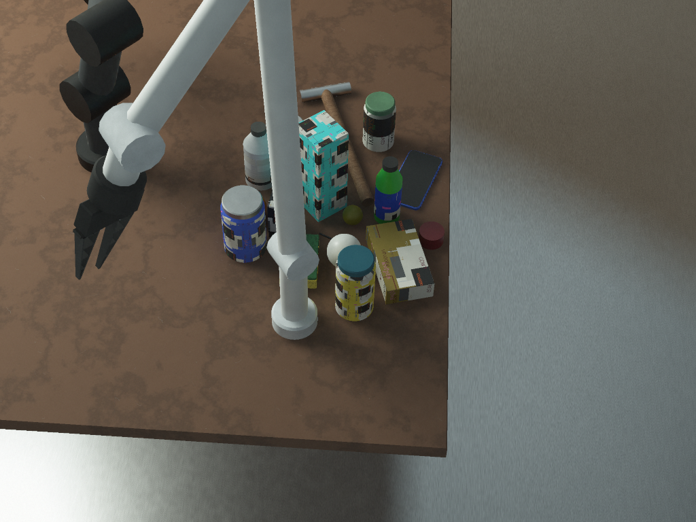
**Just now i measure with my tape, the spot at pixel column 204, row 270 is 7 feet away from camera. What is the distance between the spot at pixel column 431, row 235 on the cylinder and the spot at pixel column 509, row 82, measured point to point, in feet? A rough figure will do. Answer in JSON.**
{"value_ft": 5}

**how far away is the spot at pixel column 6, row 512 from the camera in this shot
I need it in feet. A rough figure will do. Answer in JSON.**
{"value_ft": 9}

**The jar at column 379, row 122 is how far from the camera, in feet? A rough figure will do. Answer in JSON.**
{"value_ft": 7}

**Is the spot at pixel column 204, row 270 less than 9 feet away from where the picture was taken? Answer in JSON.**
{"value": true}

